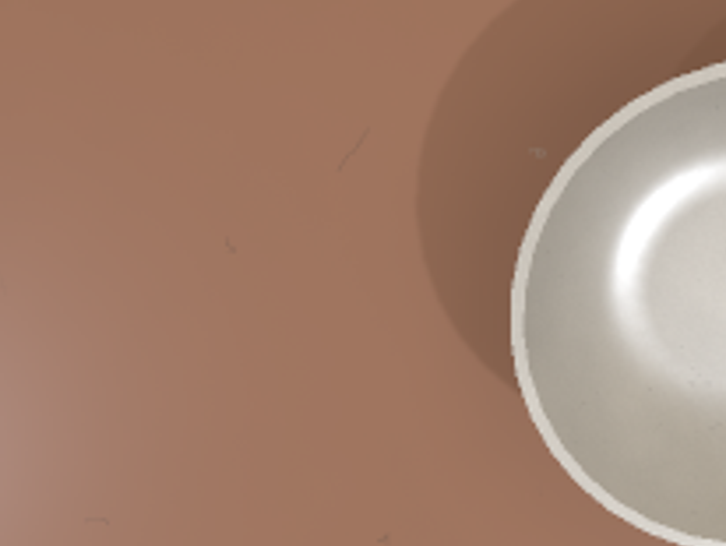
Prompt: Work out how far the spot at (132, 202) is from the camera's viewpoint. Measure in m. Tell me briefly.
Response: The spot at (132, 202) is at a depth of 0.374 m.

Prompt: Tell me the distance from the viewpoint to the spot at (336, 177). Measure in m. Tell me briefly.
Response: The camera is separated from the spot at (336, 177) by 0.368 m.

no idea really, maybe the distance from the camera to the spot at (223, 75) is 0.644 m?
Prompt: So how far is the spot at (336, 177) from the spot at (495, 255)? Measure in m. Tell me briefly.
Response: Between the spot at (336, 177) and the spot at (495, 255), the distance is 0.042 m.

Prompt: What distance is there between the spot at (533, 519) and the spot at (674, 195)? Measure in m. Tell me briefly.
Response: Taking depth into account, the spot at (533, 519) and the spot at (674, 195) are 0.09 m apart.

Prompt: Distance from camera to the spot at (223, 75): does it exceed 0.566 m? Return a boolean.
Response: False

